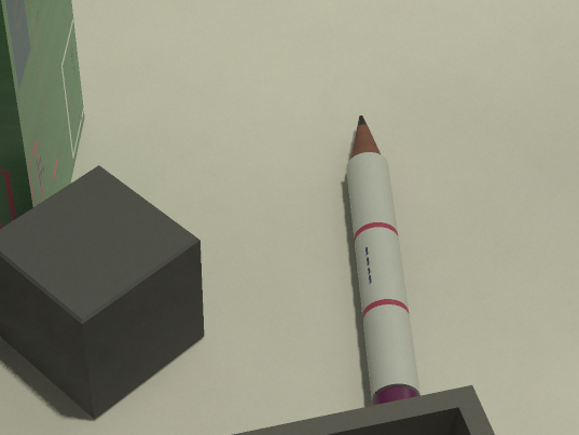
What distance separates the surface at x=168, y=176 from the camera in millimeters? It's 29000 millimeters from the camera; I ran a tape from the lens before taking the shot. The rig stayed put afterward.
Roughly 382 millimeters. The 29000 millimeters figure must have the wrong number or unit.
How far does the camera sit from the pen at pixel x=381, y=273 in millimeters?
It's 344 millimeters away.
